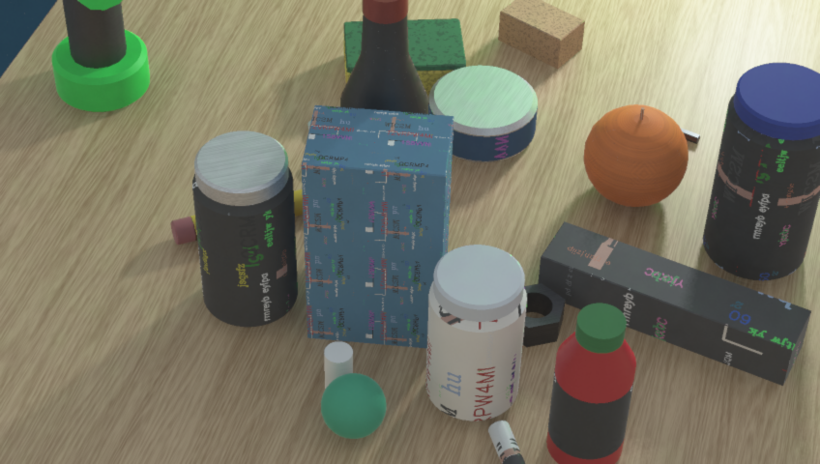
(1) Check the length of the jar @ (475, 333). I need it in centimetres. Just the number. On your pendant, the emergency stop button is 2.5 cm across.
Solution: 12
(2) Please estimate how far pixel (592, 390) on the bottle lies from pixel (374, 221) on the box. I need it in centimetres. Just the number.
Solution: 17.8
